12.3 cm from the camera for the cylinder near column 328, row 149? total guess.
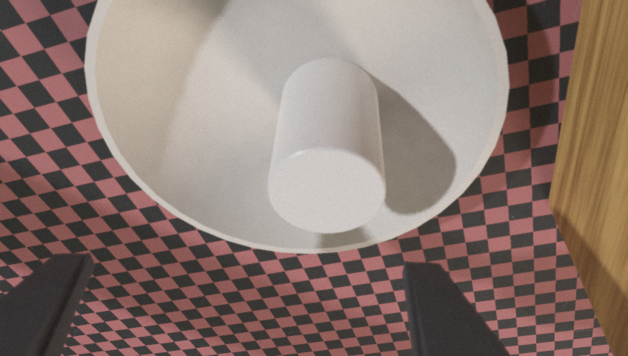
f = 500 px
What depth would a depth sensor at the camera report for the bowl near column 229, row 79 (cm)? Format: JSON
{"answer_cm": 17.8}

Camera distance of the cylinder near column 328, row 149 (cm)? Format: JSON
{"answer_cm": 13.4}

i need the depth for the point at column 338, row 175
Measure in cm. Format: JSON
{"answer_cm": 14}

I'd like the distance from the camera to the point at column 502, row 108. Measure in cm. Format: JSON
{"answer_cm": 15.3}

